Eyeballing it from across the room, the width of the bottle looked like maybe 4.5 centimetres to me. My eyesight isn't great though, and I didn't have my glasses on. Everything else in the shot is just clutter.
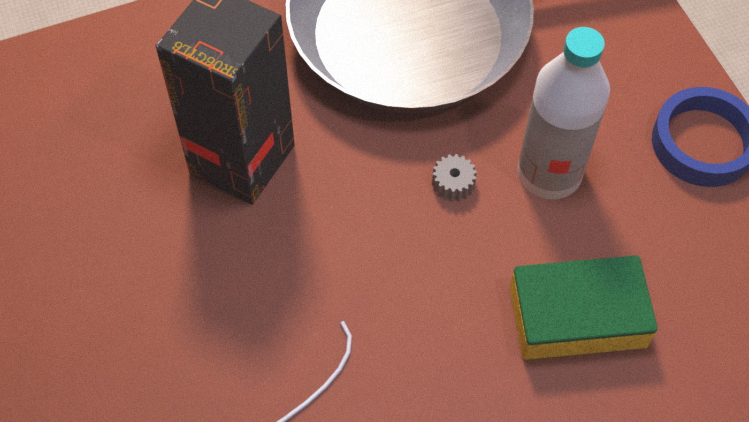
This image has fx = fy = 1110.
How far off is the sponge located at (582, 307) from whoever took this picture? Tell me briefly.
Roughly 92.4 centimetres.
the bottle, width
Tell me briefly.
roughly 6 centimetres
